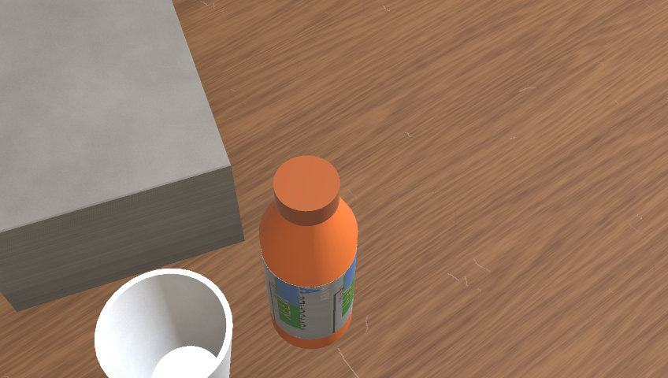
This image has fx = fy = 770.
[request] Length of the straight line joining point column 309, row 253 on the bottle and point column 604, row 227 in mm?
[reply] Roughly 230 mm.
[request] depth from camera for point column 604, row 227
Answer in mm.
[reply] The depth is 494 mm.
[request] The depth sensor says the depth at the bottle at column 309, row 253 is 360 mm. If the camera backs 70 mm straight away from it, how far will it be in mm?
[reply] That comes to 430 mm.
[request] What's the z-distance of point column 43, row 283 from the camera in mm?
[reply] 445 mm from the camera.
